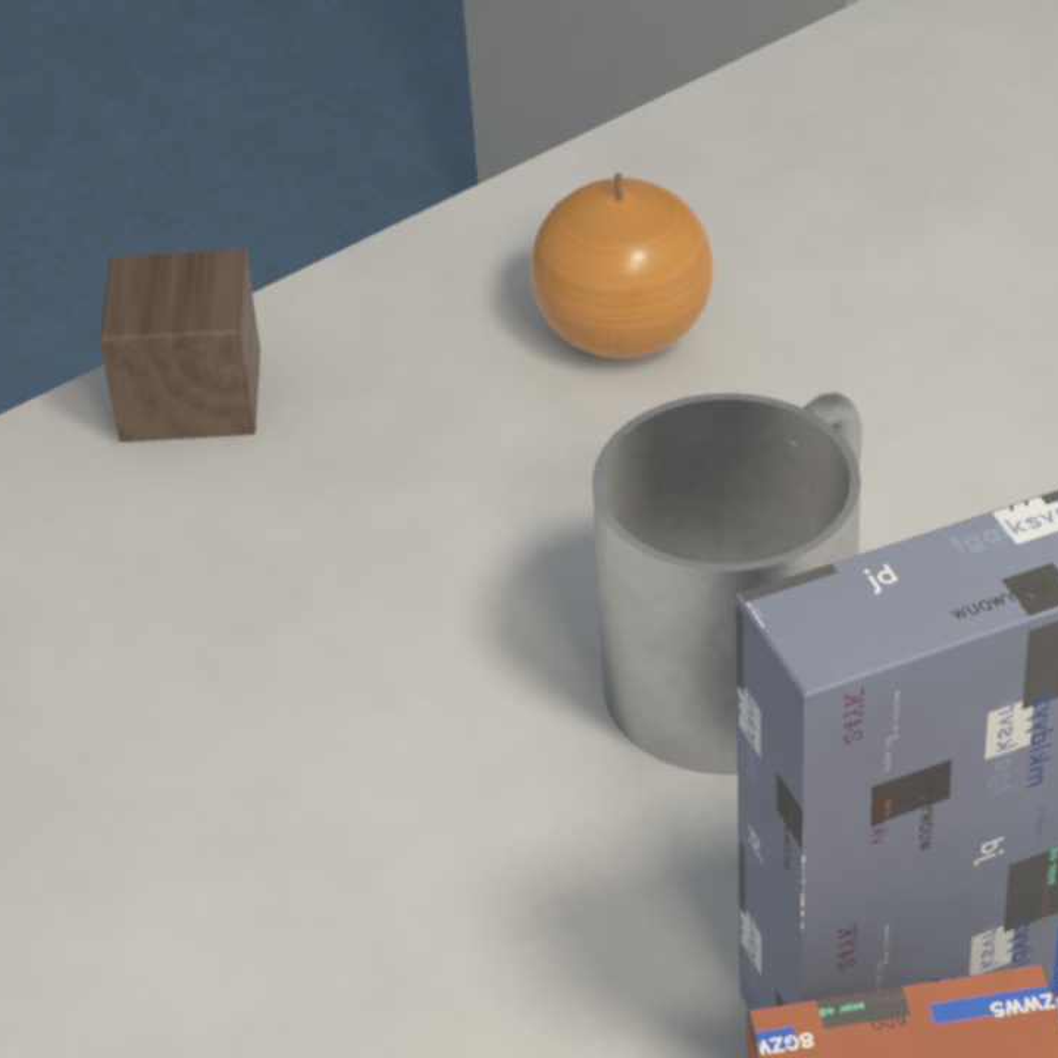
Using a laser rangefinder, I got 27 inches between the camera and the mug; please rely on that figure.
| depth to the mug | 27 inches |
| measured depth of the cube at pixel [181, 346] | 29 inches |
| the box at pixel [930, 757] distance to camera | 22 inches |
